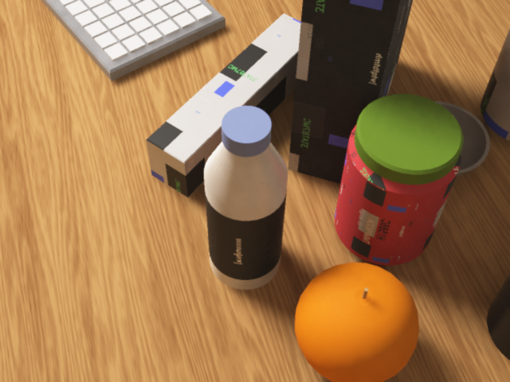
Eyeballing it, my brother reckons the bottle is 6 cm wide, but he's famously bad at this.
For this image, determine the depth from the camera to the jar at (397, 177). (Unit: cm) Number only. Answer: 47
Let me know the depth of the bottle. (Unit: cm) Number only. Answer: 45
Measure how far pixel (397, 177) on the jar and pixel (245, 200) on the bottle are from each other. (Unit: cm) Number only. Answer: 10
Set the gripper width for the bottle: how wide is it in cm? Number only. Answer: 5
